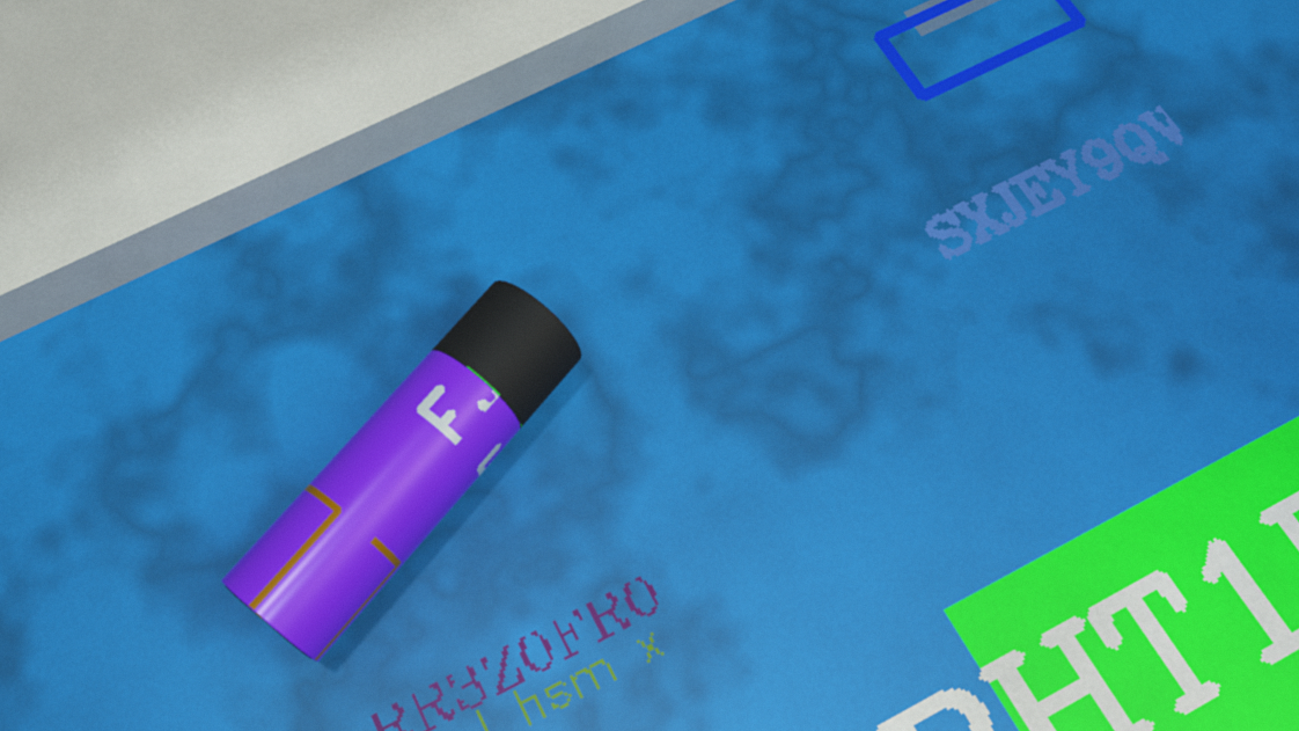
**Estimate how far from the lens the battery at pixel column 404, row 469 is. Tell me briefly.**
Depth: 7.9 in.

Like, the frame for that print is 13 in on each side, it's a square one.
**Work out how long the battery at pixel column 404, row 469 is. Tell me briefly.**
2.7 in, roughly.

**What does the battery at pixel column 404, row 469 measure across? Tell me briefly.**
roughly 0.8 in

